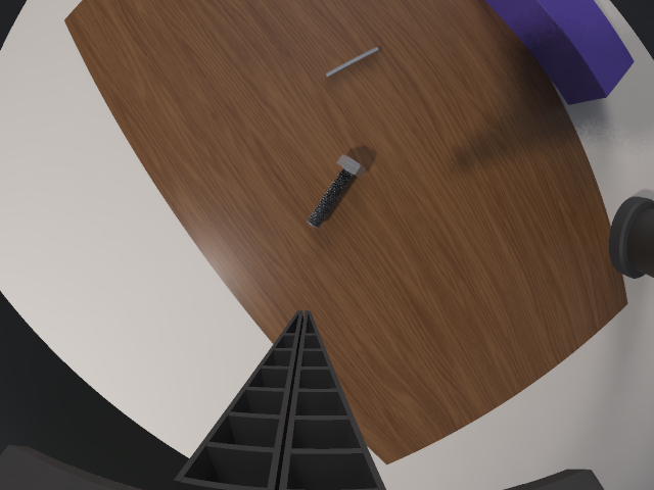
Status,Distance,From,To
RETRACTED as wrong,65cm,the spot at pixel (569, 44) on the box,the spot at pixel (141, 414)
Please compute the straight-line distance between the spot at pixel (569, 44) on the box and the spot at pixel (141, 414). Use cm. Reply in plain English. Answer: The segment joining the spot at pixel (569, 44) on the box and the spot at pixel (141, 414) has a length of 58cm.
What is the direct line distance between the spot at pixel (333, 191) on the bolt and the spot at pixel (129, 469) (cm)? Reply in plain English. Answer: The direct distance between the spot at pixel (333, 191) on the bolt and the spot at pixel (129, 469) works out to 214cm.
